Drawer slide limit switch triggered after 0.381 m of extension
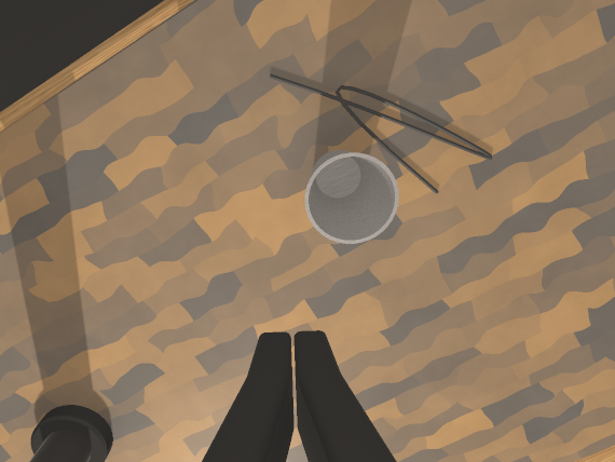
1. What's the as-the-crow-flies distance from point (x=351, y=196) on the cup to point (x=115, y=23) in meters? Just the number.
1.058
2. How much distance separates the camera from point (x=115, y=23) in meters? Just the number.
1.097
